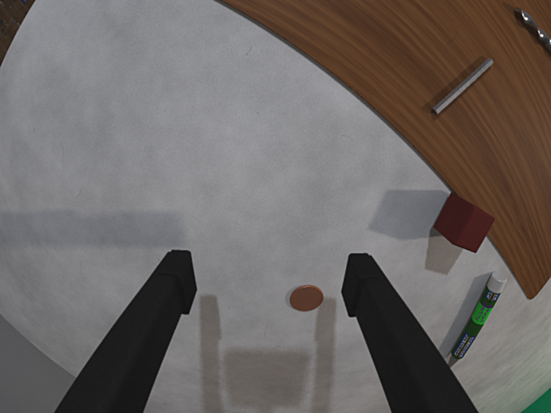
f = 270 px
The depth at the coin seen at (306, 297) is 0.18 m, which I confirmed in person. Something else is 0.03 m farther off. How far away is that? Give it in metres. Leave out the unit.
0.21
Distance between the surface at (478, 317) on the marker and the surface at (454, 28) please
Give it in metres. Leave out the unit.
0.25
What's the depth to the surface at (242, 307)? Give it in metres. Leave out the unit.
0.18
